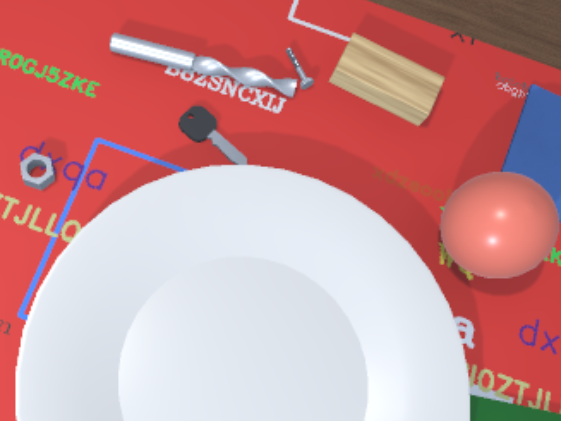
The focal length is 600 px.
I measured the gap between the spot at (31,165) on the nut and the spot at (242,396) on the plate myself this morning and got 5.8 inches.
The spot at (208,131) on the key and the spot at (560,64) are 46.3 inches apart.
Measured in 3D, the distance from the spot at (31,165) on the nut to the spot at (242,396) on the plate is 5.8 inches.
